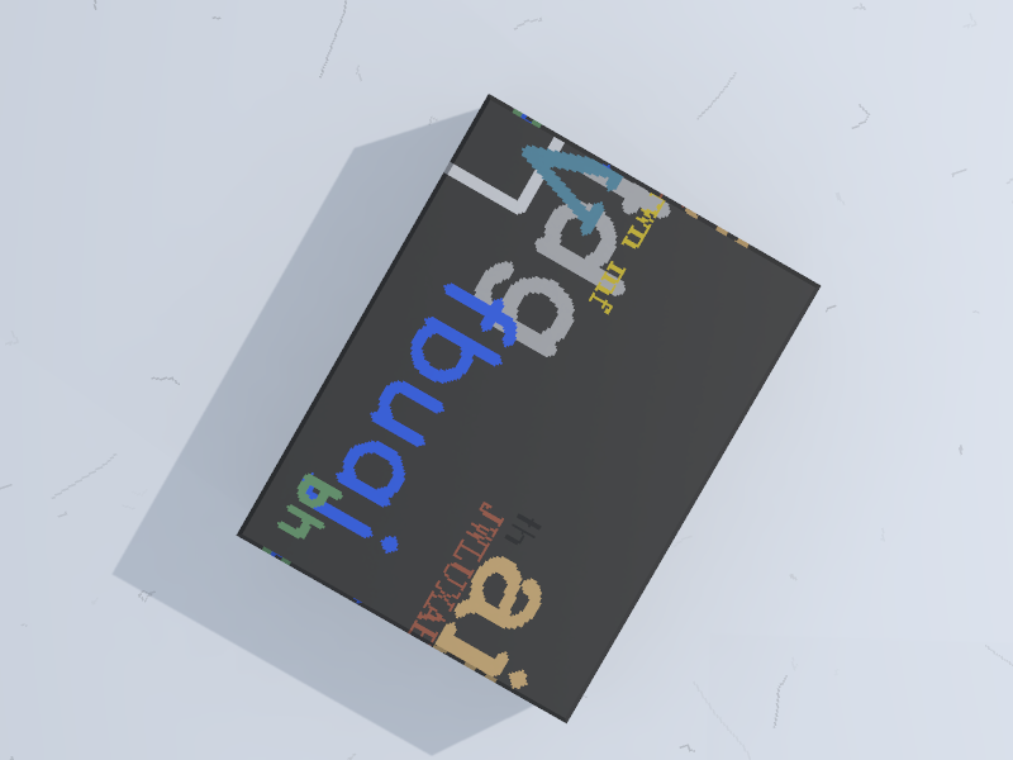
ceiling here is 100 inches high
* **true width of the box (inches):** 2.4
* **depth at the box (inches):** 14.6
